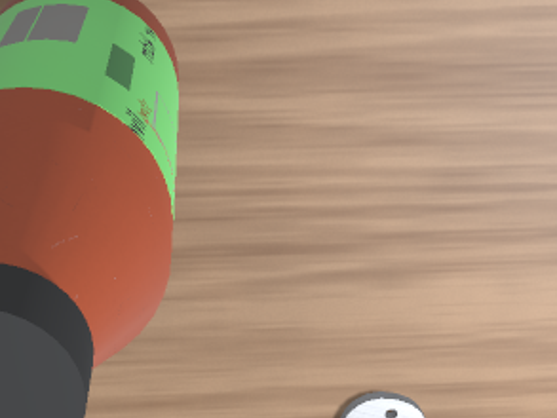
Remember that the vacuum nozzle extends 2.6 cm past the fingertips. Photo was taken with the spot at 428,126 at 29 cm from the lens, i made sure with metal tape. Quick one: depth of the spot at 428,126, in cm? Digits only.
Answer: 29
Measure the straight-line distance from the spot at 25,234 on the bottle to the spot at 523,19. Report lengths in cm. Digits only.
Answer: 17
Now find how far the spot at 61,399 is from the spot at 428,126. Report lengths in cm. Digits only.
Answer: 17
